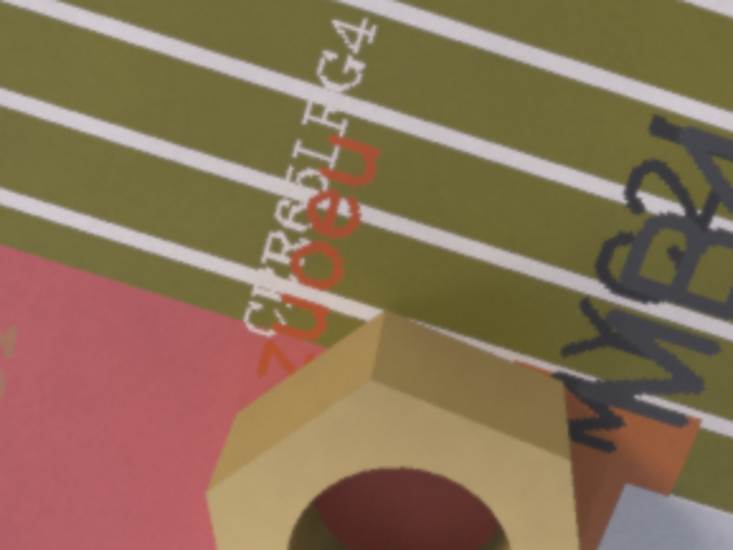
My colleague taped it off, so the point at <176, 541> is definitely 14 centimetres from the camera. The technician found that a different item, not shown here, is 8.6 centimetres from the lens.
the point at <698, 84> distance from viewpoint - 12.2 centimetres
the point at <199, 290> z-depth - 13.1 centimetres
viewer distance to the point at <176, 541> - 14 centimetres
